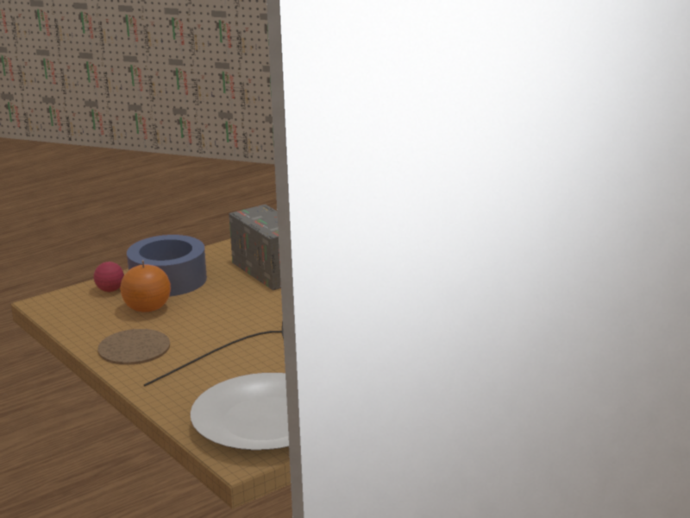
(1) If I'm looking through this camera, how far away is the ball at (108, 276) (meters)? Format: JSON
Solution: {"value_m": 1.8}
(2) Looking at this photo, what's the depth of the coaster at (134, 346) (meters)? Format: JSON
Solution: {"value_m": 1.6}
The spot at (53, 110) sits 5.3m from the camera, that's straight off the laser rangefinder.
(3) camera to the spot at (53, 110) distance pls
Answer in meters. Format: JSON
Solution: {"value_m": 5.3}
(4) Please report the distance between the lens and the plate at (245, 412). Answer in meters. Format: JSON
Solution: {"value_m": 1.5}
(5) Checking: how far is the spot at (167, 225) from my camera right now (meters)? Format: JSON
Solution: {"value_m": 4.5}
